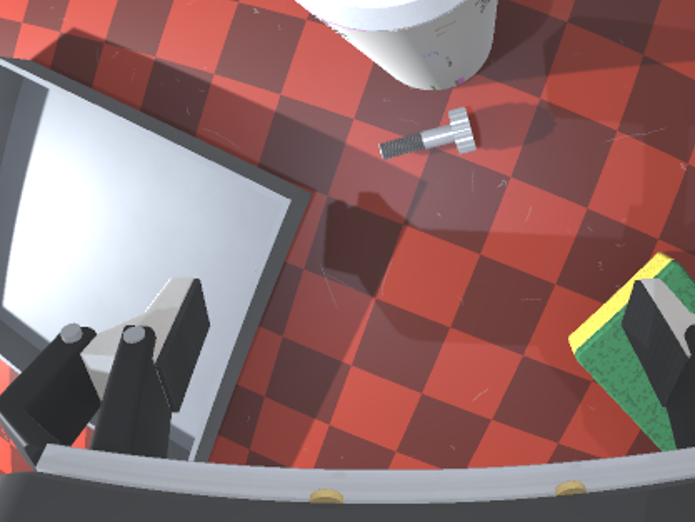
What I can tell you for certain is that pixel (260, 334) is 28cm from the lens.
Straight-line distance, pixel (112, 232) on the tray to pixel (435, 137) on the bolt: 18.4cm.
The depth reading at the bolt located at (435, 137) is 22.5cm.
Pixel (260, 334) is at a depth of 28cm.
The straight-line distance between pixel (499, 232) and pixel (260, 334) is 13.1cm.
